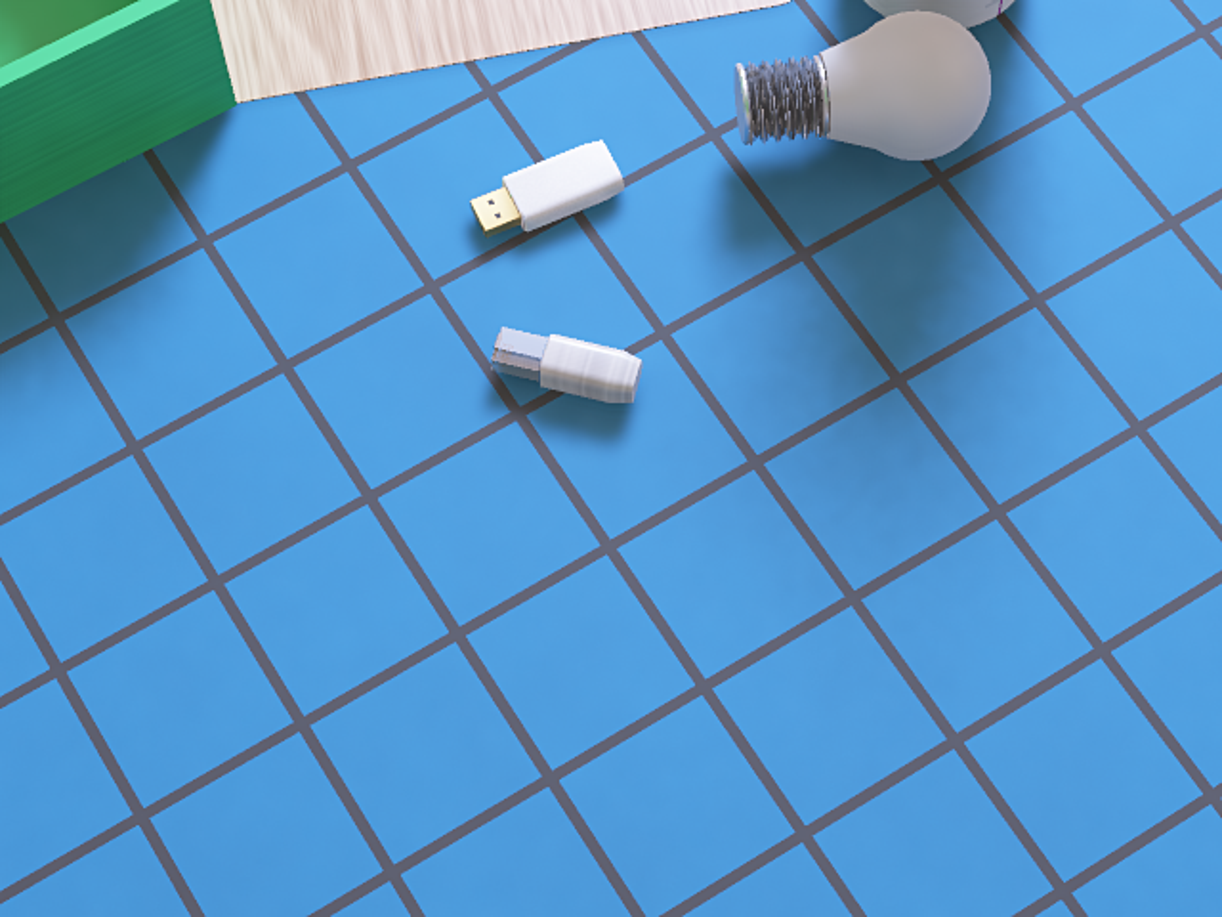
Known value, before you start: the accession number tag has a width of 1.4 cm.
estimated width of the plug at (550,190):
2 cm
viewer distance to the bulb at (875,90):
79 cm
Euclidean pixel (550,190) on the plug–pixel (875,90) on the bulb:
10 cm
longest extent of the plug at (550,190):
5 cm
